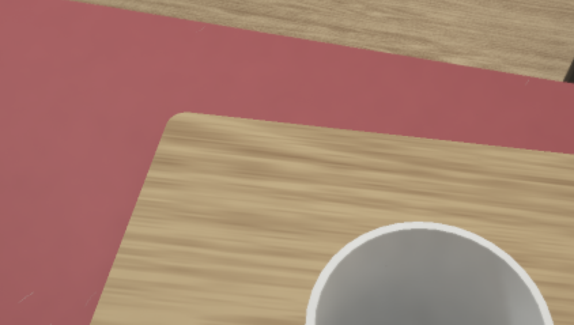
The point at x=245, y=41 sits 46 cm from the camera.
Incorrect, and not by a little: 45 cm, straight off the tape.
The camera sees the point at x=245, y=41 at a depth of 45 cm.
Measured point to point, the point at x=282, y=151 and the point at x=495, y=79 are 17 cm apart.
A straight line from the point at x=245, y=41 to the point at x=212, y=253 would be 19 cm long.
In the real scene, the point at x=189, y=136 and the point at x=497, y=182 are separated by 20 cm, point to point.
